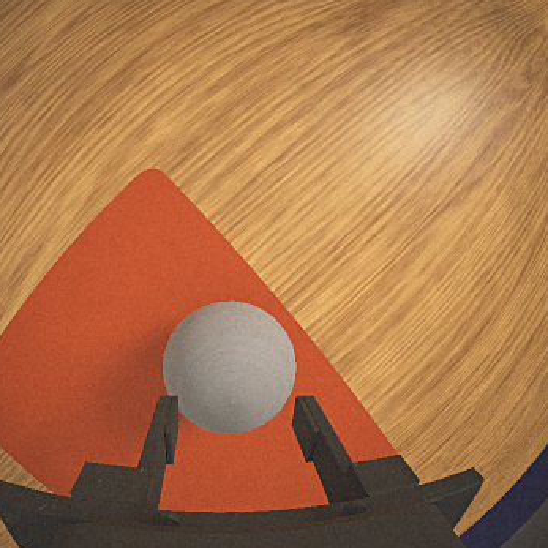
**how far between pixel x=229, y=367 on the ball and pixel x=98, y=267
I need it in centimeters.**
The 3D distance between pixel x=229, y=367 on the ball and pixel x=98, y=267 comes to 10.3 cm.

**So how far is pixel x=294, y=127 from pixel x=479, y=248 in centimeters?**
As the crow flies, pixel x=294, y=127 to pixel x=479, y=248 is 17.3 cm.

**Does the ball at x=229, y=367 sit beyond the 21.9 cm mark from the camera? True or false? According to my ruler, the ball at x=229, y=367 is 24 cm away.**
True

